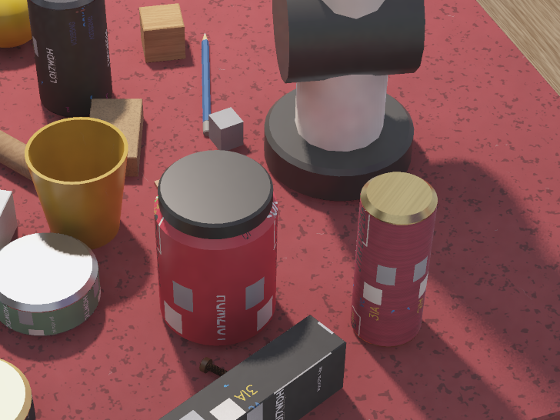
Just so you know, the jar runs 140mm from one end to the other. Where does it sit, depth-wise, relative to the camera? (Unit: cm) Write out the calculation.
Real size ≈ 14.0 cm (your figure)
Edges: (215, 150), (215, 344)
Size in pixels = 344 - 150 = 194 px
Focal length ≈ 1370 px
Distance = focal length * real size / size in pixels = 1370 * 14.0 / 194 = 98.9 cm
